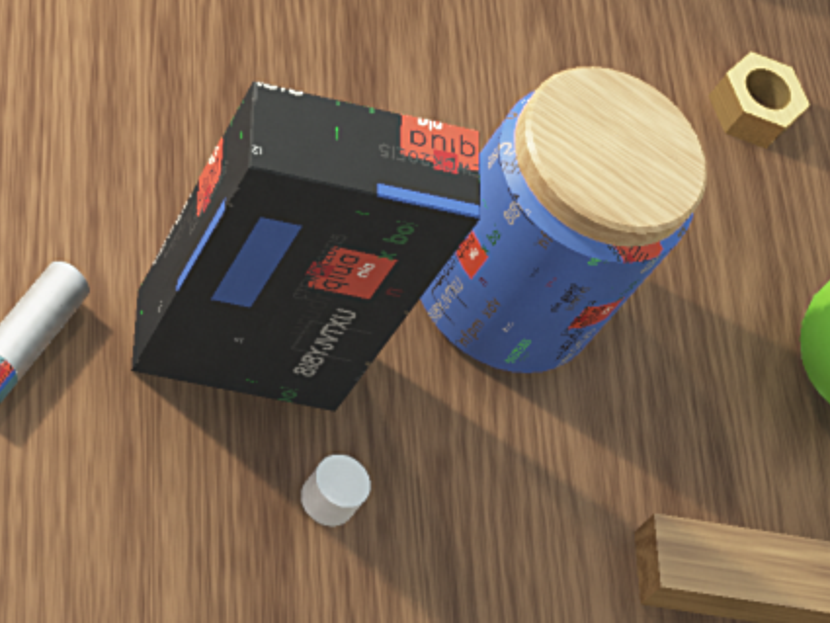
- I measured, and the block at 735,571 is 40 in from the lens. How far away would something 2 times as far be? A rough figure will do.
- 80 in.
